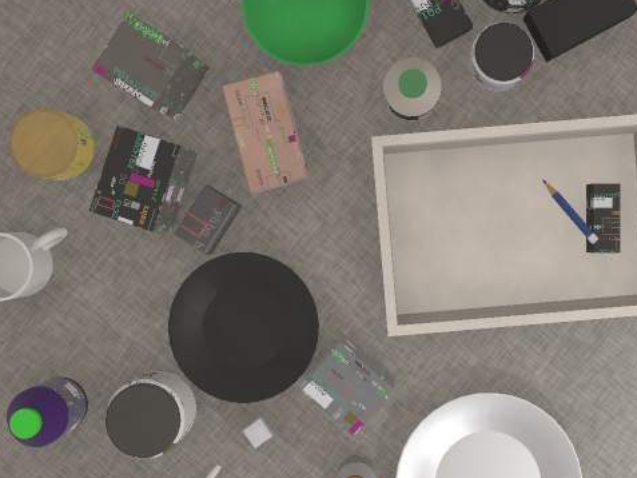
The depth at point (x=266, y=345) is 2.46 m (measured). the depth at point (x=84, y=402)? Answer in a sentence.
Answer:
The depth is 2.45 m.
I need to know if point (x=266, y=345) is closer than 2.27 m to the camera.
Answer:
no
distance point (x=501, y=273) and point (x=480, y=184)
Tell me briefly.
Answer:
Straight line: 0.12 m.
